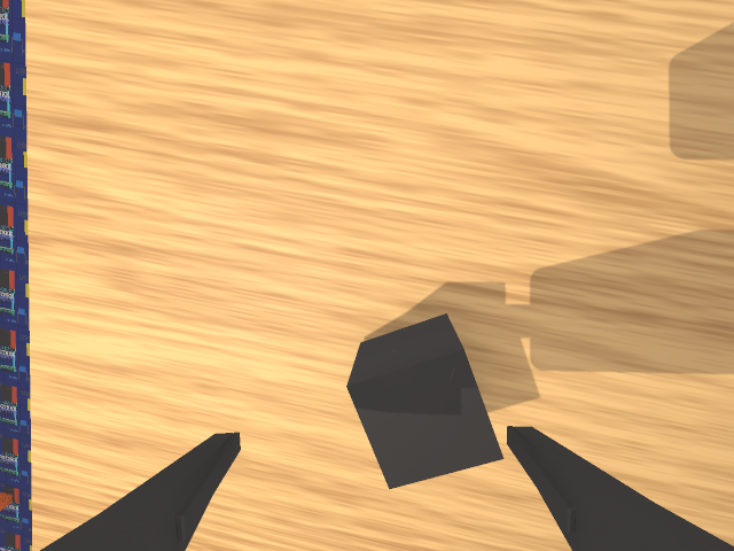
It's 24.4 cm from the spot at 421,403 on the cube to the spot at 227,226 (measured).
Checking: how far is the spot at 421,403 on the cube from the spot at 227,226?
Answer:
24.4 cm
